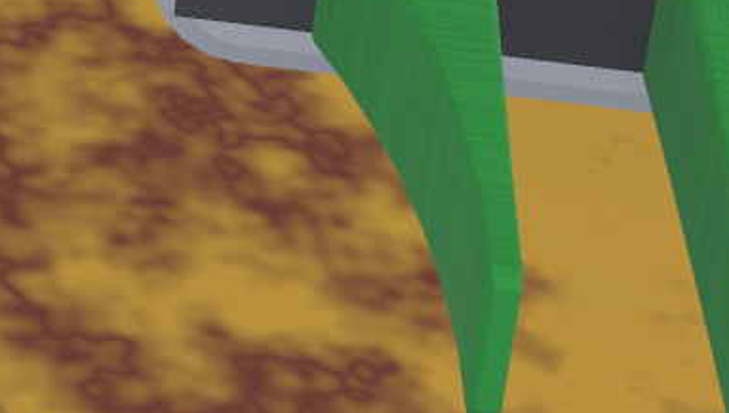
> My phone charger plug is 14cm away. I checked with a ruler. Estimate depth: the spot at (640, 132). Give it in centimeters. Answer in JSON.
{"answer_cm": 62.2}
